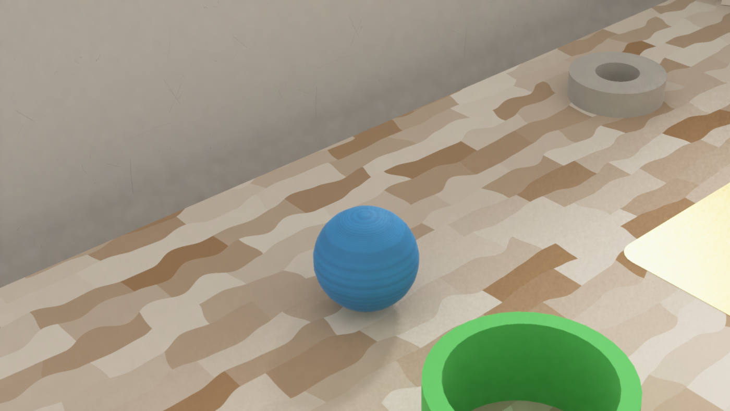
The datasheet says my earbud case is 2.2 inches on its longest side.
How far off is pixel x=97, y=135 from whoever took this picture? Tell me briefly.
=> Roughly 26 inches.
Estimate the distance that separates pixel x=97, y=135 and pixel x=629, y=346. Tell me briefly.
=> About 13.9 inches apart.
